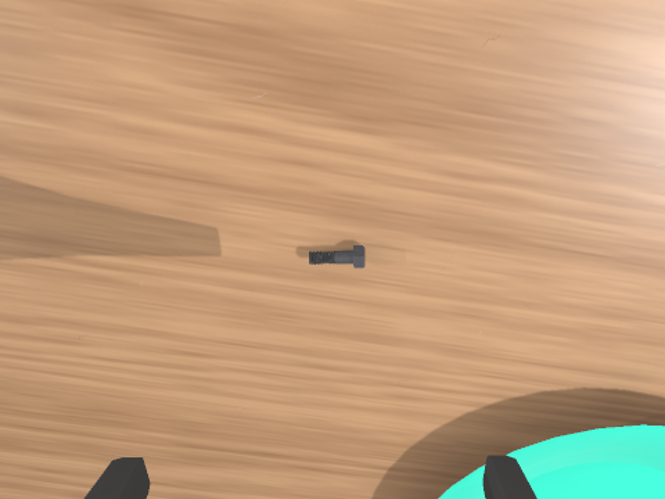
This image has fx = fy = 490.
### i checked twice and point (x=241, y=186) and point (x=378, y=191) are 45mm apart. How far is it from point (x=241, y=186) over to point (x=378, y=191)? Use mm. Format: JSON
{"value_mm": 45}

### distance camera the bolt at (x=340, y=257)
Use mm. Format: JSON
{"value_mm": 165}

